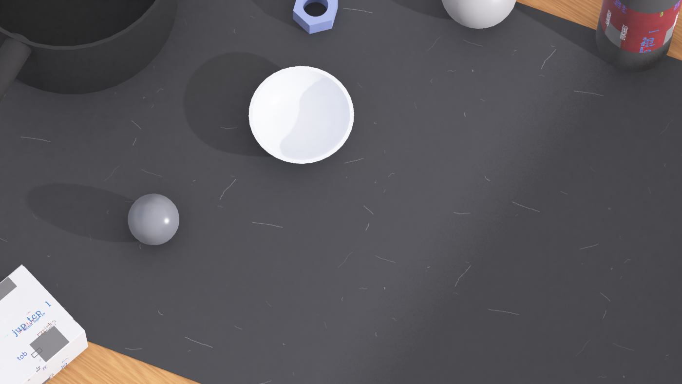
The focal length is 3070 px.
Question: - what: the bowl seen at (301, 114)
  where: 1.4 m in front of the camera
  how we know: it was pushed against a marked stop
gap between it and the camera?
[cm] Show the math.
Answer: Depth: about 140.0 cm (as stated)
There's nothing to calculate: the depth is 140.0 cm.
